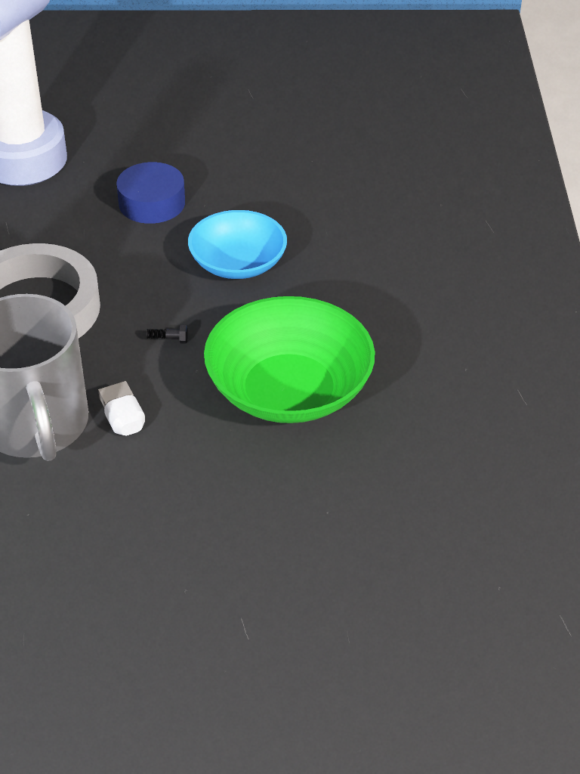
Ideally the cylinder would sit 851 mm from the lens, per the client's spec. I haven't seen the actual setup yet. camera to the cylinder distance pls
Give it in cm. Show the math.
True size ≈ 5.6 cm
Edges: (117, 196), (184, 189)
Size in the image = √((184 - 117)² + (196 - 189)²) = 67 px
Focal length ≈ 1350 px
Distance = focal length × true size / size in the image = 1350 × 5.6 / 67 = 112.8 cm
